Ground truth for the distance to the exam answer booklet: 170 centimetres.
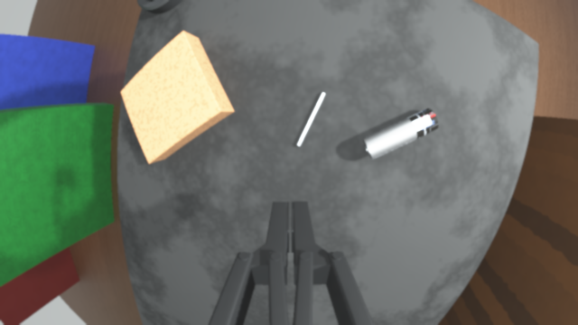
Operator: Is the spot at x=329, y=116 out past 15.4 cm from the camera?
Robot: Yes.
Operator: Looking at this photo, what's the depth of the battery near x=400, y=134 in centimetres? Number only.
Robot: 18.1
